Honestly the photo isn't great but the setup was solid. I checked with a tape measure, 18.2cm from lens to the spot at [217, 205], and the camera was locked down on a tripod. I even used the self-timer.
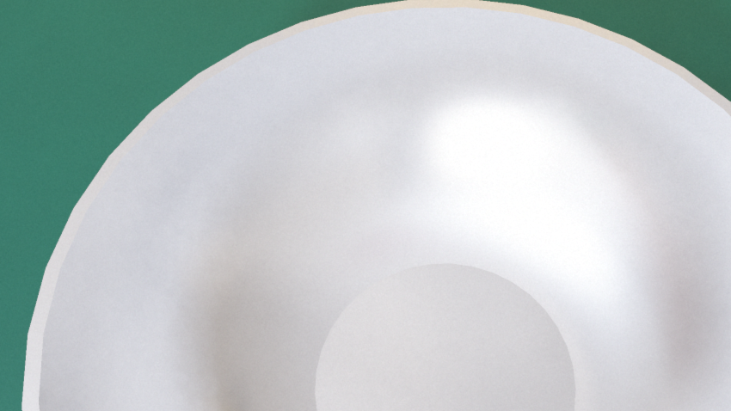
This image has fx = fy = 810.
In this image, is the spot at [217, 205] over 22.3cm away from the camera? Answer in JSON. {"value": false}
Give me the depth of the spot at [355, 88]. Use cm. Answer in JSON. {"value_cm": 18.8}
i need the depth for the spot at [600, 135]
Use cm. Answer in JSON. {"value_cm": 18.2}
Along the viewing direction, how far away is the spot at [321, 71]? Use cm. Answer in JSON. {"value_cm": 18.4}
